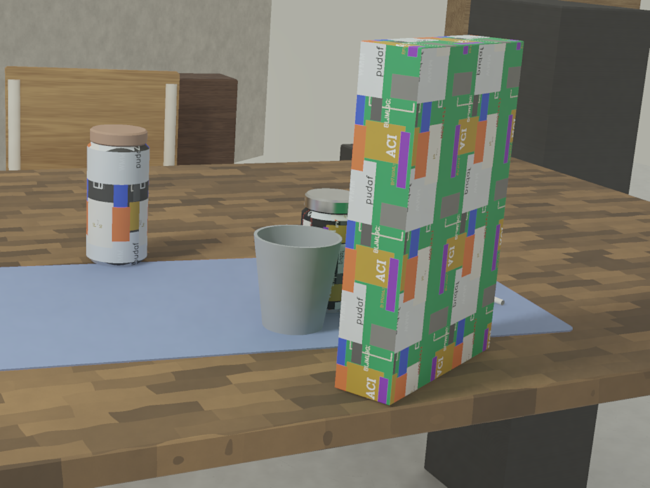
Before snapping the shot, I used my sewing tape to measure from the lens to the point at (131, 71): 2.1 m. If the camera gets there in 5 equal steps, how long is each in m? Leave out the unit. 0.42
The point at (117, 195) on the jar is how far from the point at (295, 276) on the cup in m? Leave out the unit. 0.218
